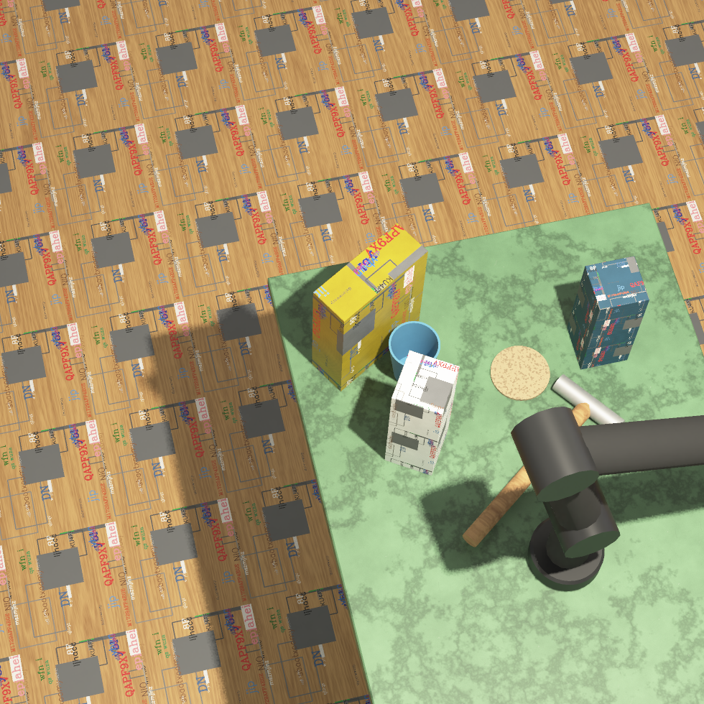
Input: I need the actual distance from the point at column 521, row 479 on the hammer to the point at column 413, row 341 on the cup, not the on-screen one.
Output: 0.8 feet
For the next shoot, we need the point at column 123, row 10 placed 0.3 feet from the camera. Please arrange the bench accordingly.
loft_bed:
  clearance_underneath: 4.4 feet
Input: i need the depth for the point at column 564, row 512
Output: 7.5 feet
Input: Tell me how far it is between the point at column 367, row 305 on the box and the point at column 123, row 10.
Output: 5.4 feet
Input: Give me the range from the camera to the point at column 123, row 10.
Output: 12.8 feet
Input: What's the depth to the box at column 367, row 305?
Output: 8.1 feet
